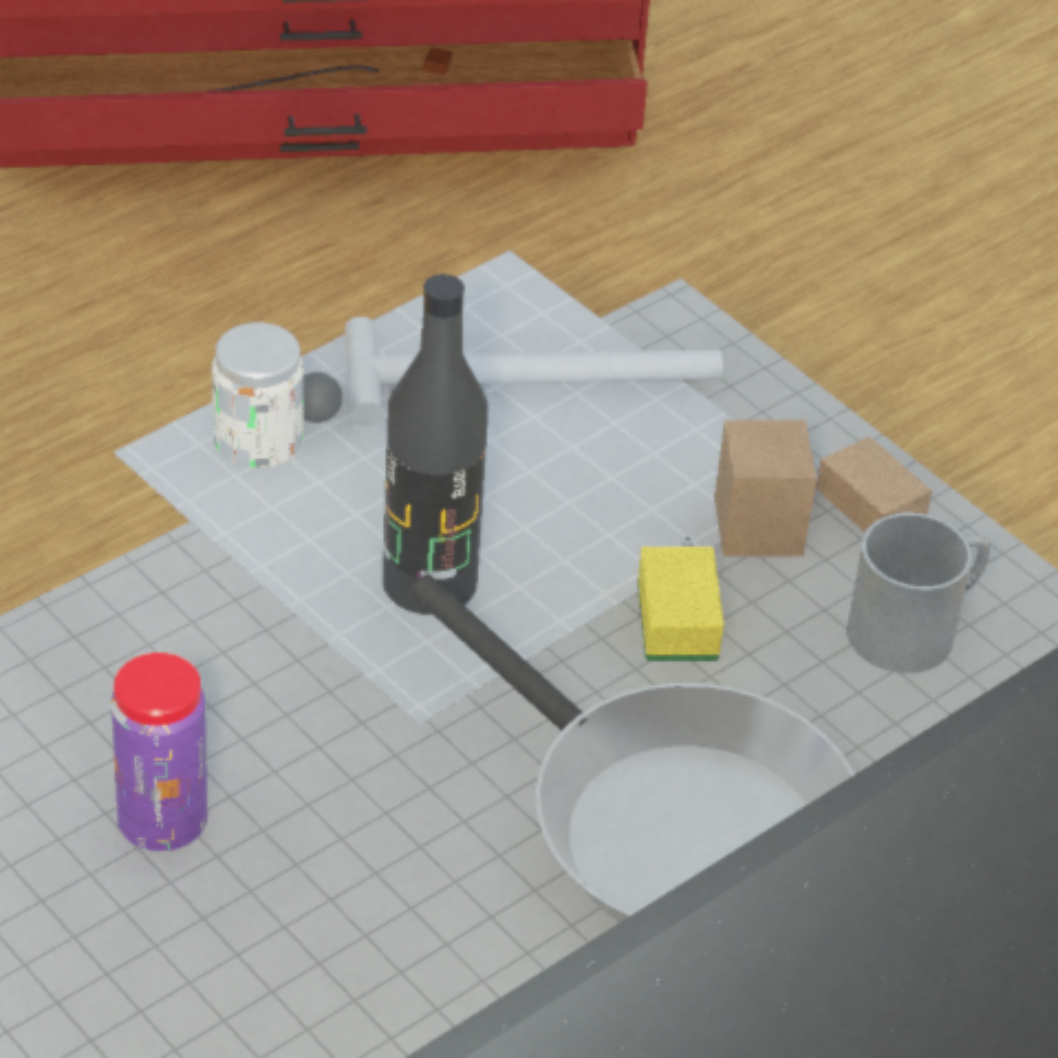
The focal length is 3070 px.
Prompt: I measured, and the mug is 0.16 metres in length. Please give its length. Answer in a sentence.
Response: I'll go with the given 0.16 metres.

